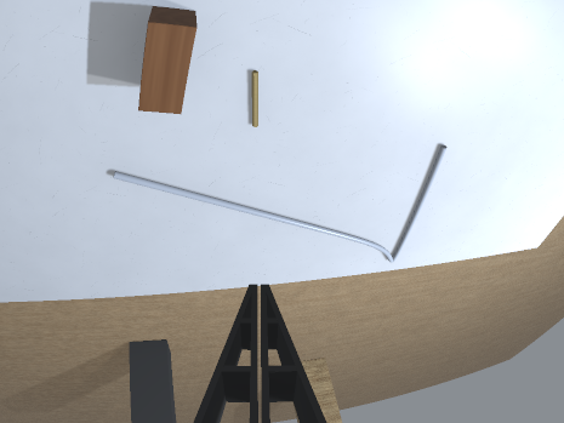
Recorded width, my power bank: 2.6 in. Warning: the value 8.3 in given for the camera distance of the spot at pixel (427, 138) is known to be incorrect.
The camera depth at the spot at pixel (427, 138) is 14.4 in.
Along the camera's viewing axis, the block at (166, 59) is 8.6 in out.
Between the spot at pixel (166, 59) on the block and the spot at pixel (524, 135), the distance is 15.9 in.
